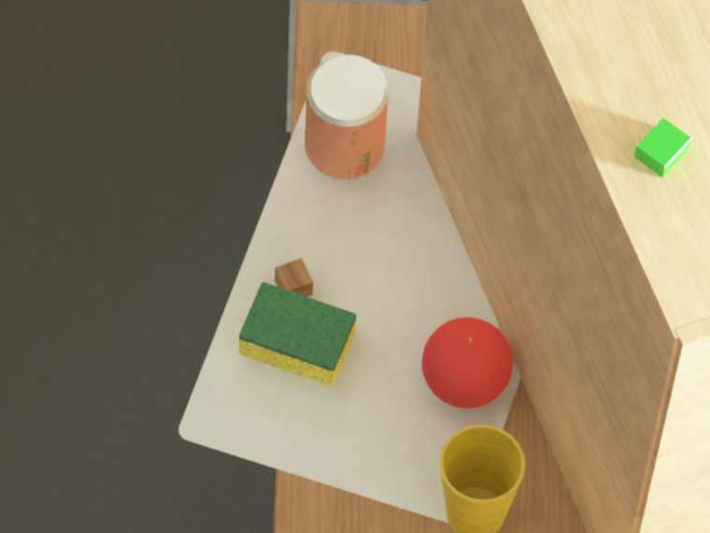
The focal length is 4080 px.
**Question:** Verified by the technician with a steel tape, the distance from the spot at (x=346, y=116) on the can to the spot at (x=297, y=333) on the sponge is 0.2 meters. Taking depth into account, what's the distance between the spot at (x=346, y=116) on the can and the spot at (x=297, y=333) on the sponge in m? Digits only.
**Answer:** 0.2

